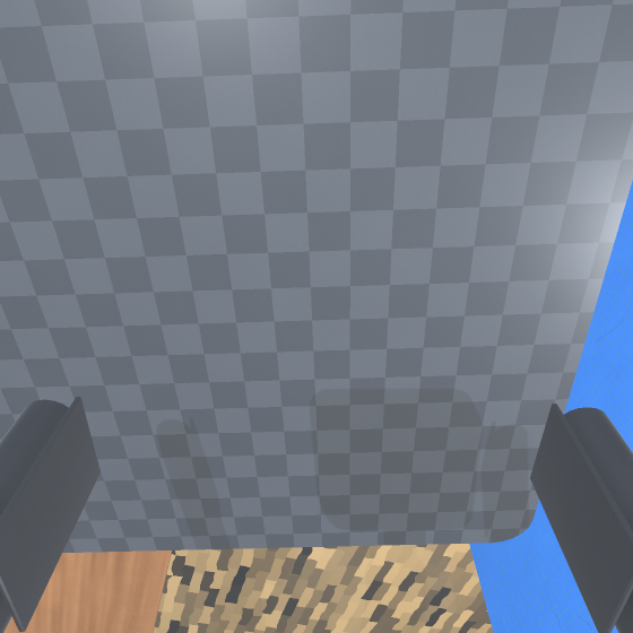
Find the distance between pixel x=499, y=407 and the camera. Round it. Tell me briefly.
Estimated at 18 cm.
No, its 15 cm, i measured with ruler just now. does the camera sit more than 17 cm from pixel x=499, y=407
No
